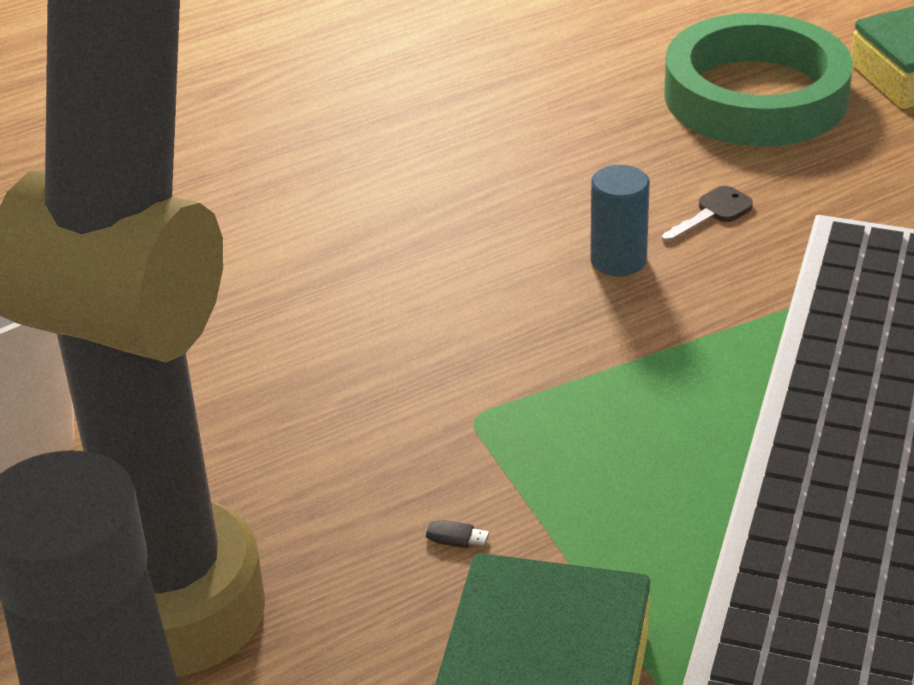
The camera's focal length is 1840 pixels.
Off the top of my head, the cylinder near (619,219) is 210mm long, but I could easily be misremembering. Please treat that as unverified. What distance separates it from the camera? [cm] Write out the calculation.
Physical size ≈ 5.4 cm
Endpoints: (619, 275), (620, 165)
Size in pixels = sqrt((620 - 619)^2 + (275 - 165)^2) = 110 px
Distance from the camera = focal length * physical size / size in pixels = 1840 * 5.4 / 110 = 90.3 cm
